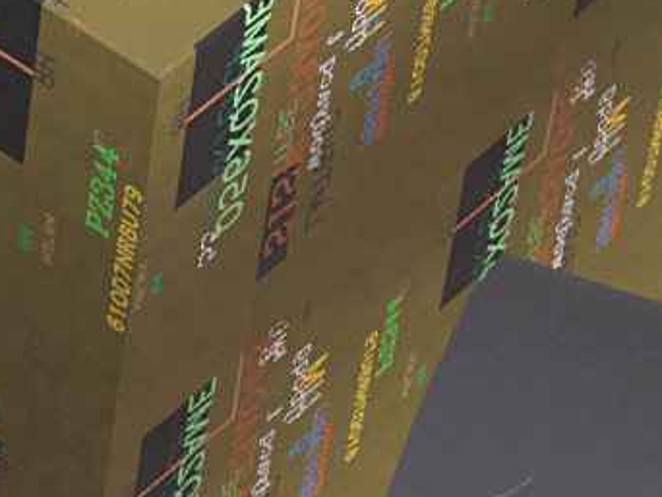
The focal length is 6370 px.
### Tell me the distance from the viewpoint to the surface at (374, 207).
108 cm

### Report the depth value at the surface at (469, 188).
111 cm

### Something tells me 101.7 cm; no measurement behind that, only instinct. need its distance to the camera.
111 cm

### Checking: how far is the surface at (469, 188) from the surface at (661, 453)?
31.5 cm

